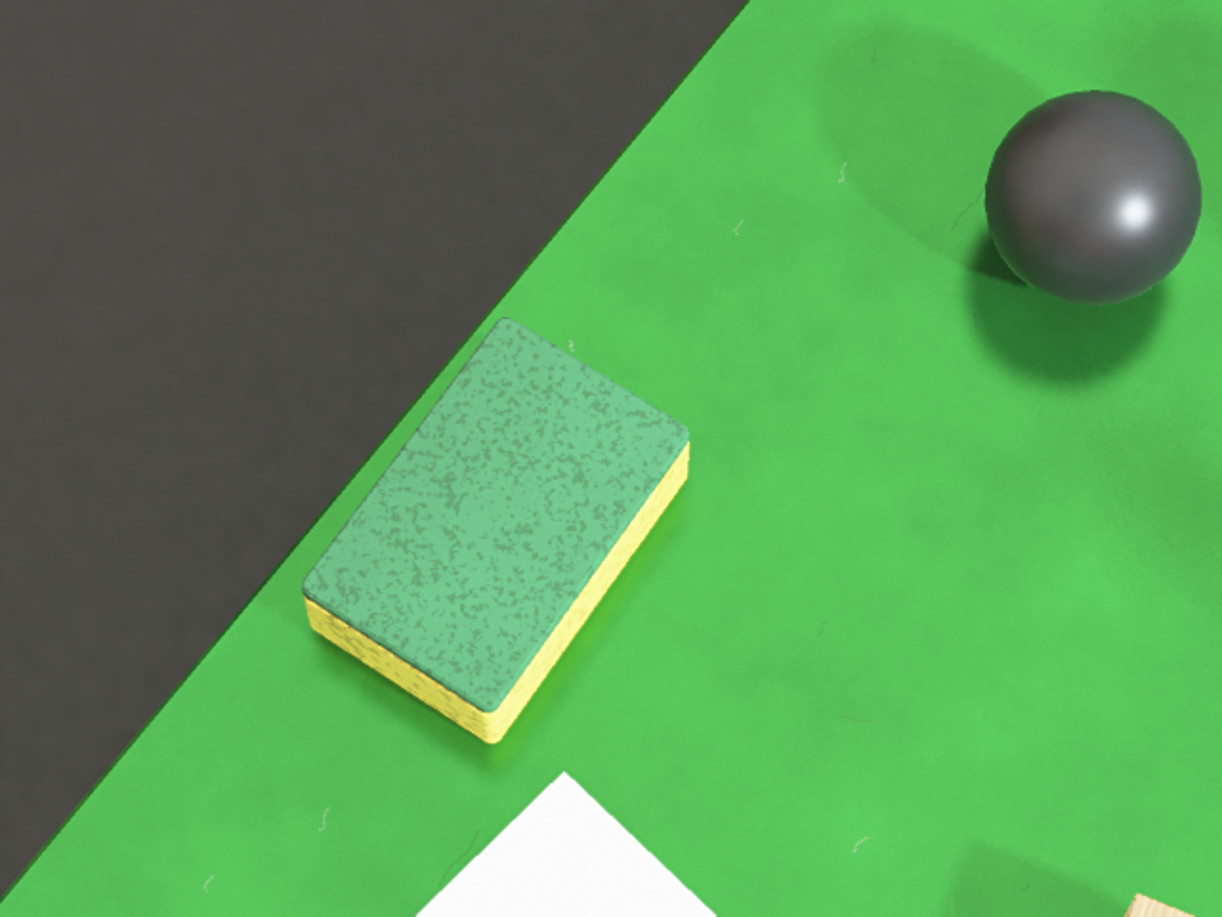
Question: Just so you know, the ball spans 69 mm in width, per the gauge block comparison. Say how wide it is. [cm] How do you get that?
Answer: True size: about 6.9 cm (given)
There's nothing to calculate: the width is 6.9 cm.
